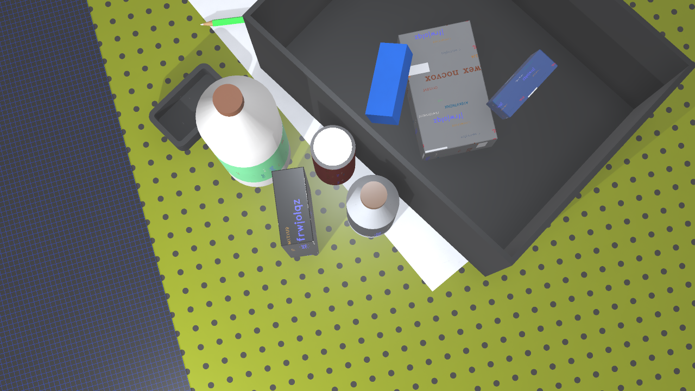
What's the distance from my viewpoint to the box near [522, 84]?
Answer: 46.6 inches
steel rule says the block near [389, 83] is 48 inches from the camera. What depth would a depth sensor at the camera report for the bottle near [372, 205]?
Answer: 43.6 inches
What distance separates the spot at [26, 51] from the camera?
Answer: 79.6 inches
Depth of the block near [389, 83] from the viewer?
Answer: 48 inches
